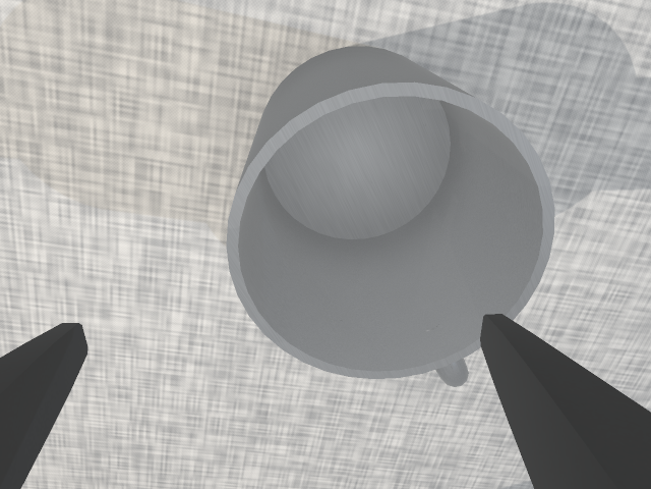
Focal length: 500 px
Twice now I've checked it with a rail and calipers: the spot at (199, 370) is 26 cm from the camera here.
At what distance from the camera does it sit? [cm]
26 centimeters
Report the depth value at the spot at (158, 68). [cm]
19.3 centimeters
